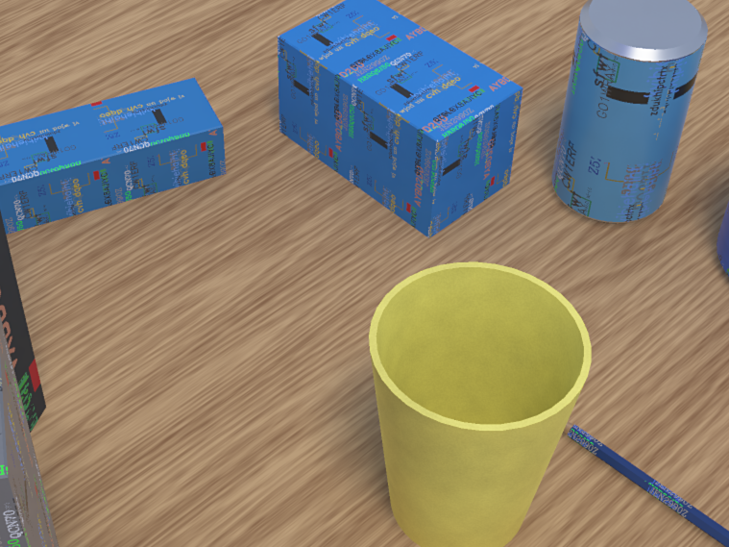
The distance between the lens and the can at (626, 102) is 678 millimeters.
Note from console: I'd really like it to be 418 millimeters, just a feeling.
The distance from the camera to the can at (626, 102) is 678 millimeters.
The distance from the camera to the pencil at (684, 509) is 605 millimeters.
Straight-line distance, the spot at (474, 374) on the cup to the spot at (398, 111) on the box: 168 millimeters.
